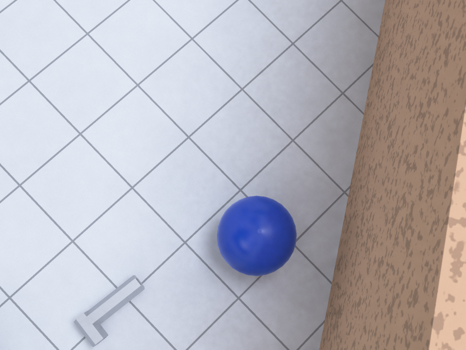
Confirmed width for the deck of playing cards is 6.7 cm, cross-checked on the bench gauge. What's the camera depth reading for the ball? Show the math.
Actual span ≈ 3.8 cm
Opposite edges: (228, 264), (284, 207)
Span in the image = sqrt((284 - 228)^2 + (264 - 207)^2) = 80 px
Focal length ≈ 650 px
Distance from the camera = focal length * actual span / span in the image = 650 * 3.8 / 80 = 30.9 cm
